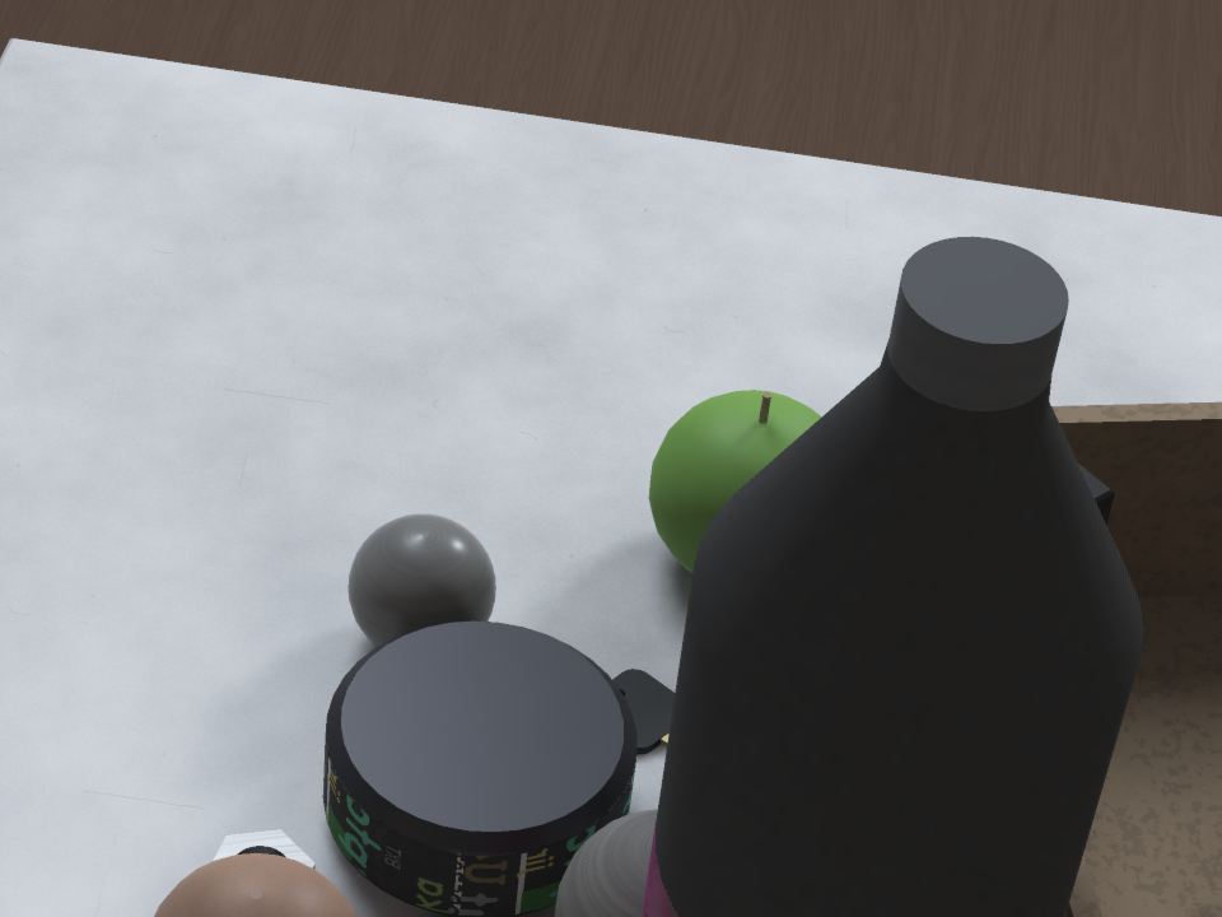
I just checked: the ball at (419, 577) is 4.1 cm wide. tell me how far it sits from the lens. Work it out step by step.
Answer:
Physical size ≈ 4.1 cm, as given
Endpoints: (349, 590), (489, 558)
Apparent size = √((489 - 349)² + (590 - 558)²) = 144 px
Focal length ≈ 3150 px
Depth = focal length · physical size / apparent size = 3150 · 4.1 / 144 = 89.7 cm
